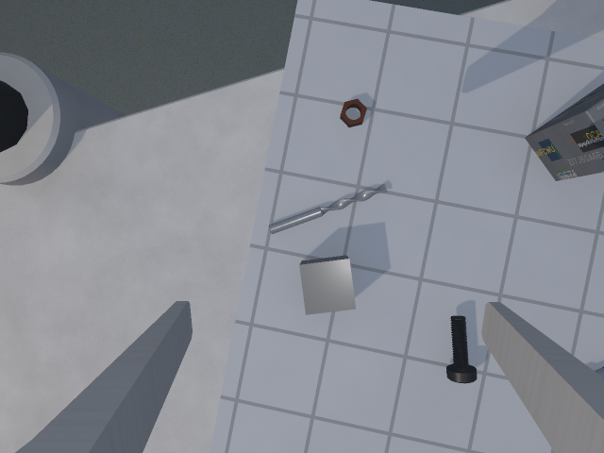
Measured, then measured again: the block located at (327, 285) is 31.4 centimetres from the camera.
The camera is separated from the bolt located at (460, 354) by 33.1 centimetres.
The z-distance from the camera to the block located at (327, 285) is 31.4 centimetres.
